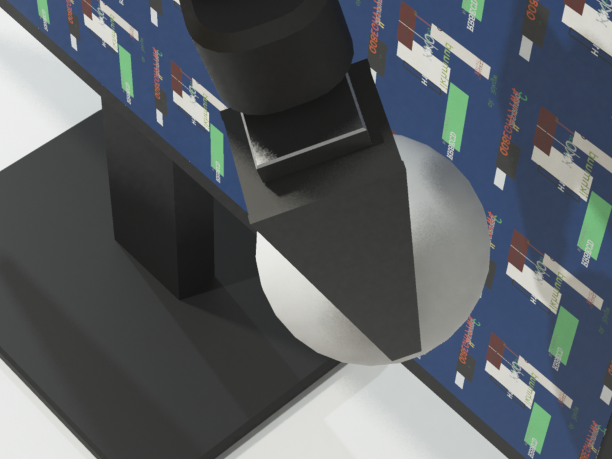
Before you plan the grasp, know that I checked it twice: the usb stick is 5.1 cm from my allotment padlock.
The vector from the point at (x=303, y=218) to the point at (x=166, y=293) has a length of 54 cm.
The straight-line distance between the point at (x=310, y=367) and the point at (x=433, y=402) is 6.7 cm.
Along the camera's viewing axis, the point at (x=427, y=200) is 43.5 cm out.
